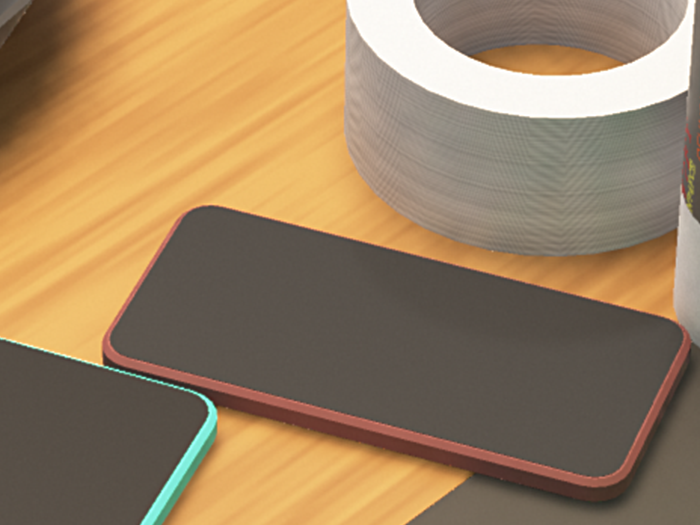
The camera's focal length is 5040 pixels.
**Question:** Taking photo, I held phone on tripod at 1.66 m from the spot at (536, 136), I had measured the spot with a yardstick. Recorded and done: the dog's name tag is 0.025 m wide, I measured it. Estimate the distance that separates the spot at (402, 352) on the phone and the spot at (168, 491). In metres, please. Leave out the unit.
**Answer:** 0.1

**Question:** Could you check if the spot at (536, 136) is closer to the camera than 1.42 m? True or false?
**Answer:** False.

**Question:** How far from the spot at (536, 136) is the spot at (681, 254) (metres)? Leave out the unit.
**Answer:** 0.06

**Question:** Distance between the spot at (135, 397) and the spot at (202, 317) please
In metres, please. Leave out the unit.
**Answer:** 0.04

